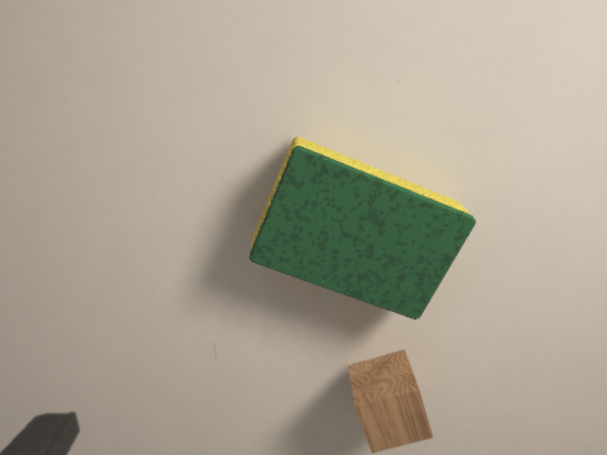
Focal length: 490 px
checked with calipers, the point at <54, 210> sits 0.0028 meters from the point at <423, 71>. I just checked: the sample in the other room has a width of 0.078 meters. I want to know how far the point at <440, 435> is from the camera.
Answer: 0.359 meters.
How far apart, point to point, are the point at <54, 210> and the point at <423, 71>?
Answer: Roughly 0.22 meters. The 0.0028 meters figure must have the wrong number or unit.
